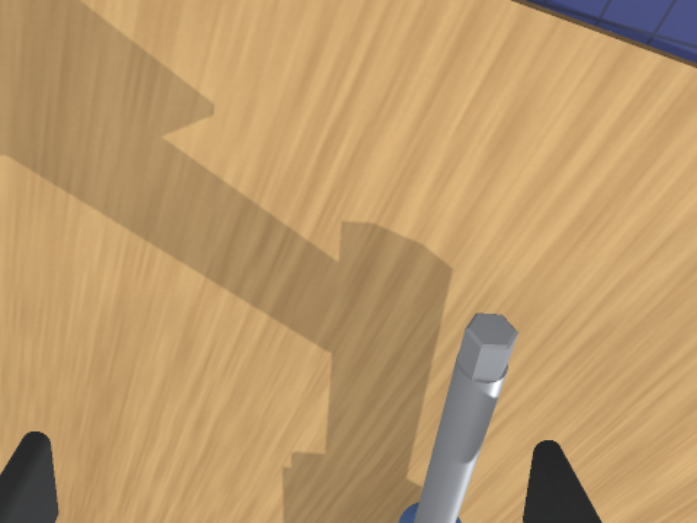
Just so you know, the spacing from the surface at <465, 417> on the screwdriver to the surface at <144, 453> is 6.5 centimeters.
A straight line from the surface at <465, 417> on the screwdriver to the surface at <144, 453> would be 6.5 centimeters long.
